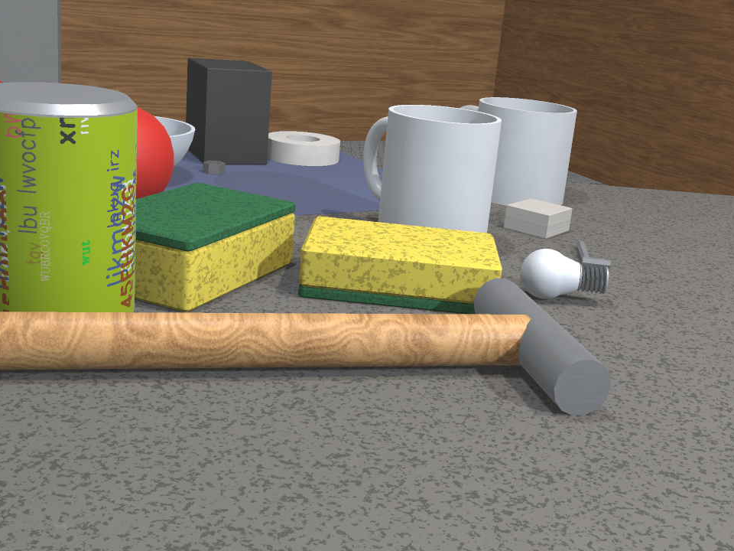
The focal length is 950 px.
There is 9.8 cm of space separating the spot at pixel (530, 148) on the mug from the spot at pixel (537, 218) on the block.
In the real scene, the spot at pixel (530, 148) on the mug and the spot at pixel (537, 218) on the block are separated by 9.8 cm, point to point.
